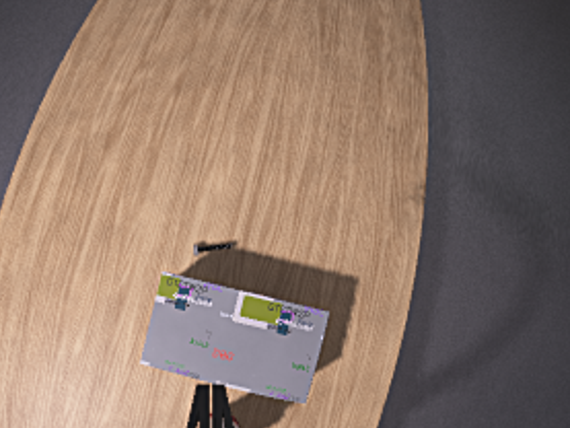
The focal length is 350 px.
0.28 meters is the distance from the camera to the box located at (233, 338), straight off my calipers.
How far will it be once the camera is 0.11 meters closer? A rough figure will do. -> 0.17 meters
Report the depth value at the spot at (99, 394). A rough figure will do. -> about 0.31 meters
